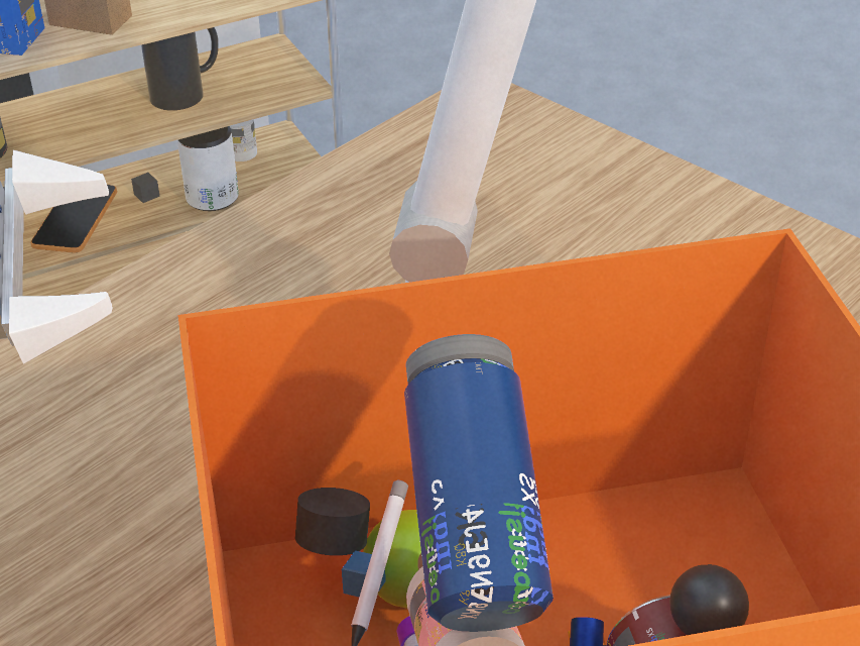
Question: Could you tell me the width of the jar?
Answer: 64 mm

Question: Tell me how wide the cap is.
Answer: 48 mm

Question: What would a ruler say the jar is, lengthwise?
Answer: 160 mm

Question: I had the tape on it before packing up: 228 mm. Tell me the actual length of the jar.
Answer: 228 mm

